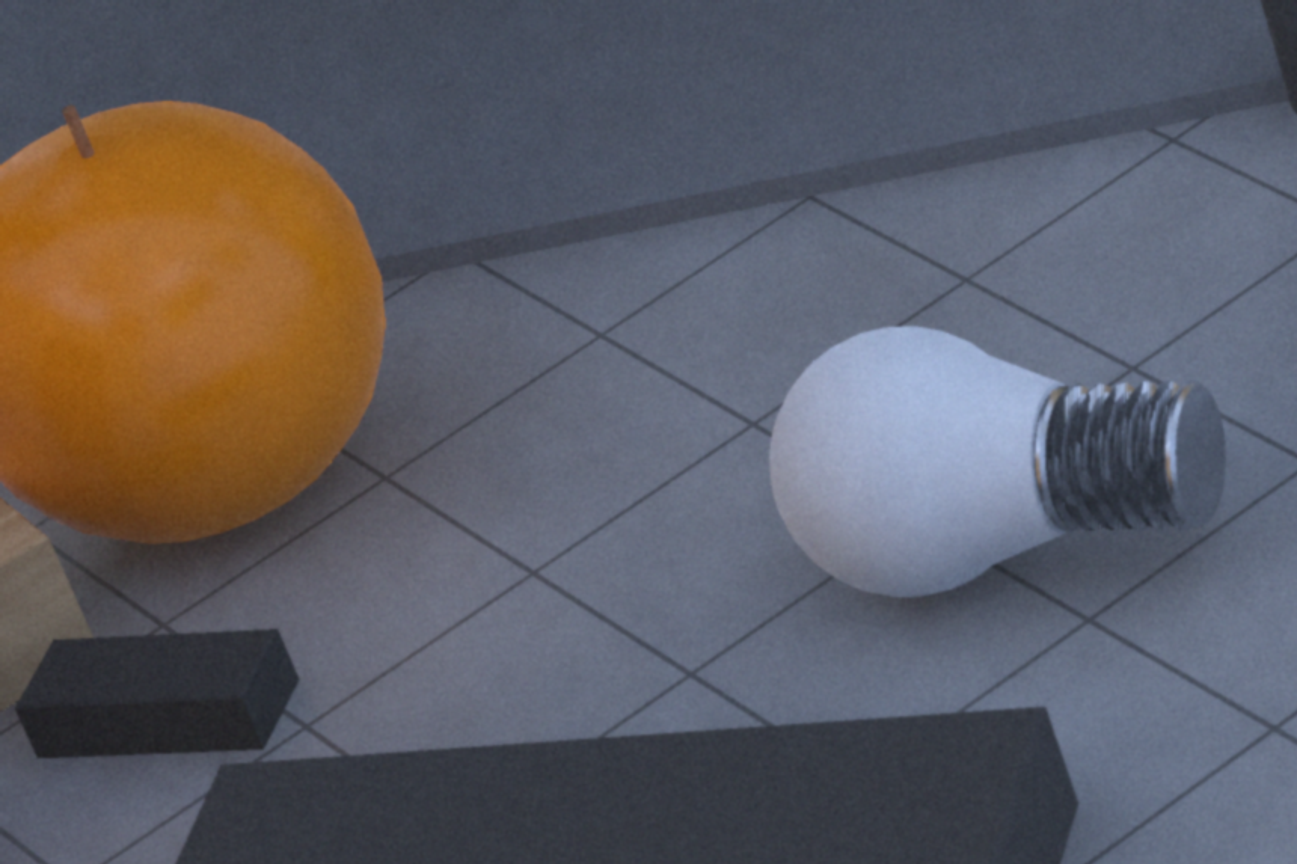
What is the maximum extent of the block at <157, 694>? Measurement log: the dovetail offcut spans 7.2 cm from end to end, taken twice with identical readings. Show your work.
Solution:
Depth ≈ 114.7 cm
Endpoints: (18, 701), (295, 688)
Span in pixels = √((295 - 18)² + (701 - 688)²) = 277 px
Focal length ≈ 6400 px
Physical span = depth × span in pixels / focal length = 114.7 × 277 / 6400 = 5.0 cm
